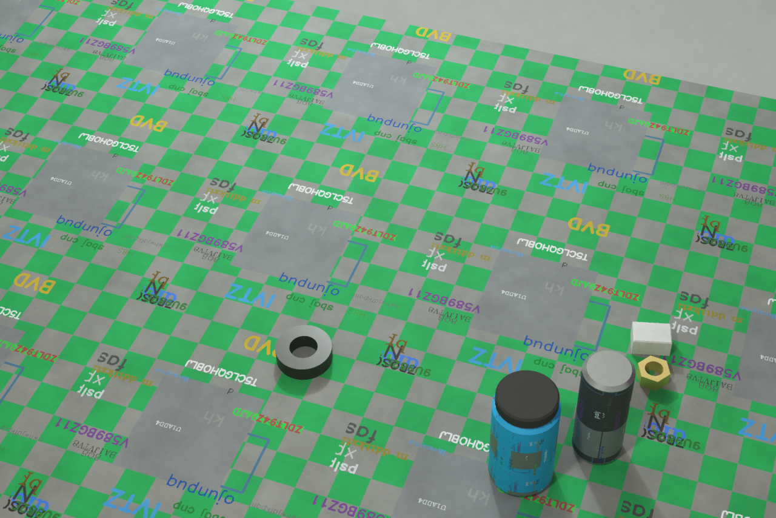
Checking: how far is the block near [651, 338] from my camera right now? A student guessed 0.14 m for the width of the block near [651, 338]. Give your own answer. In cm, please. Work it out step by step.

Actual span ≈ 4.5 cm
Edges: (631, 337), (671, 340)
Apparent span = √((671 − 631)² + (340 − 337)²) = 40 px
Focal length ≈ 1330 px
Depth = focal length × actual span / apparent span = 1330 × 4.5 / 40 = 149.6 cm
